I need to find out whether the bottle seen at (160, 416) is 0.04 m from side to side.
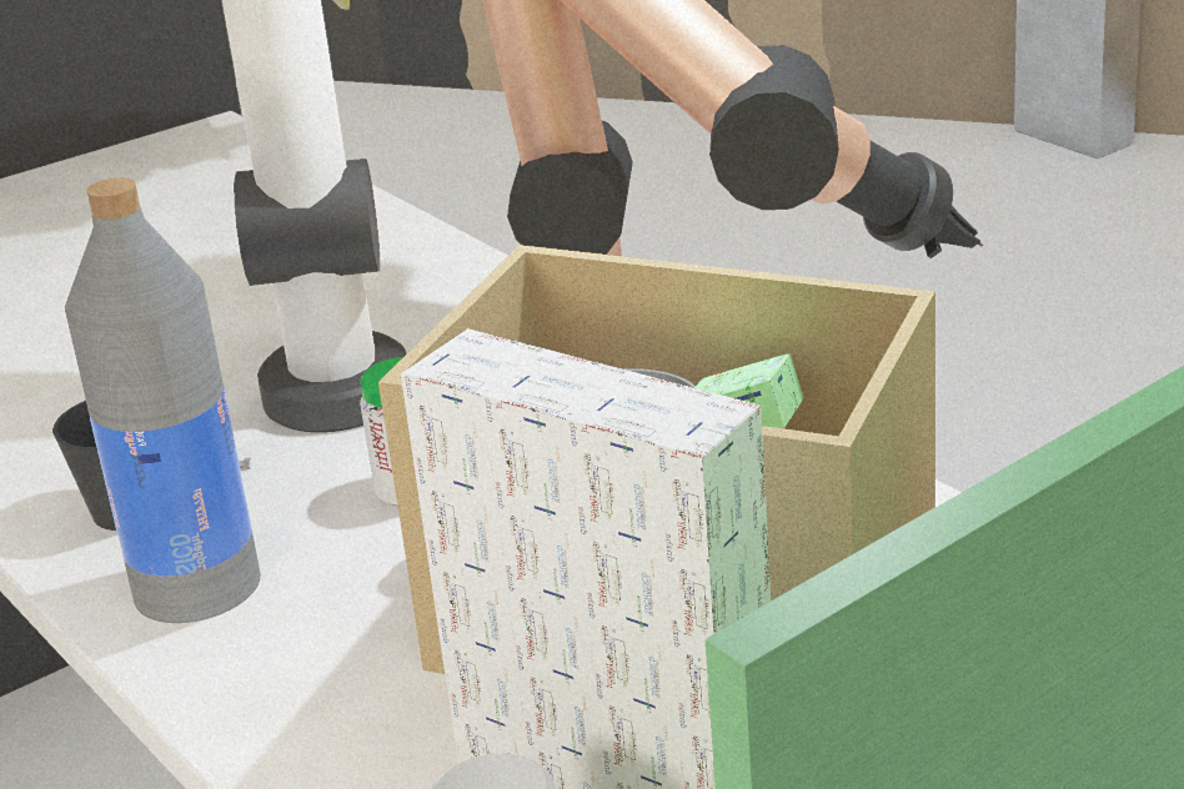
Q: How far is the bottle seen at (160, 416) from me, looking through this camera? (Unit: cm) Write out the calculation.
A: Physical span ≈ 8.5 cm
Edge pixels: (89, 412), (222, 386)
Span in the image = √((222 − 89)² + (412 − 386)²) = 136 px
Focal length ≈ 1880 px
Depth = focal length × physical span ÷ span in the image = 1880 × 8.5 ÷ 136 = 117.5 cm
